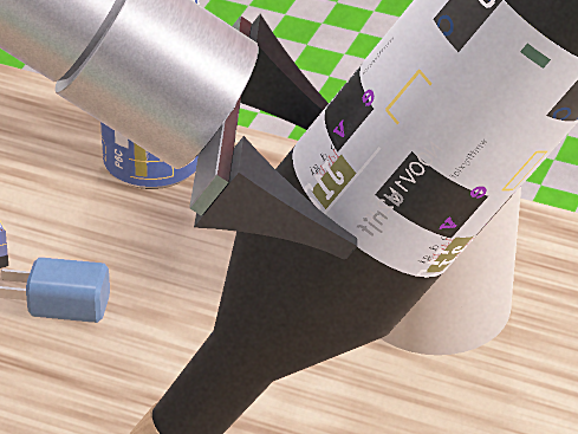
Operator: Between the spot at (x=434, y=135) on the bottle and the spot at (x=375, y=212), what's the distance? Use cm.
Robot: 3.9
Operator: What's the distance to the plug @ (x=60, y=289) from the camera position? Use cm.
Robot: 109.7
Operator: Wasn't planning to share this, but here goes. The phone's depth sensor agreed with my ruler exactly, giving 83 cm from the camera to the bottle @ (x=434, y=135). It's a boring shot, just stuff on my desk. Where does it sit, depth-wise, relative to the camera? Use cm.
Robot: 83
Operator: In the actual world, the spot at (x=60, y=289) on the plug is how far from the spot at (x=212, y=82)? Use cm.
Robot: 28.5
